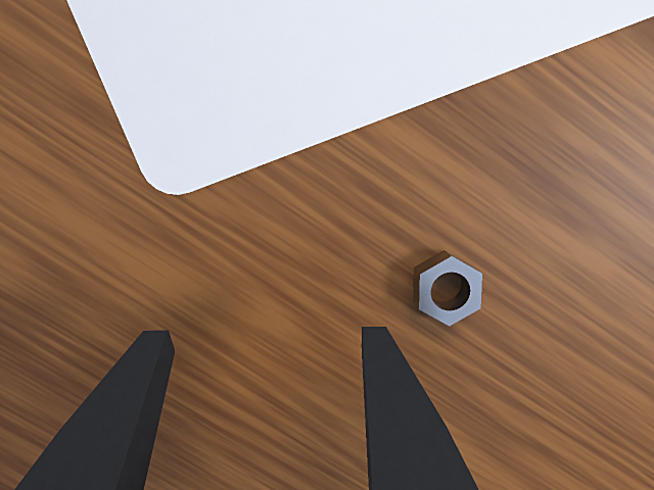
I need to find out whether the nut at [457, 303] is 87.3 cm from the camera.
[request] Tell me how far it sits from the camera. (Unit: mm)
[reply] 179 mm
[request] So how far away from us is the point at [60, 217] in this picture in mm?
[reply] 176 mm
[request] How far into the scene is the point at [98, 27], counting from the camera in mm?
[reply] 166 mm
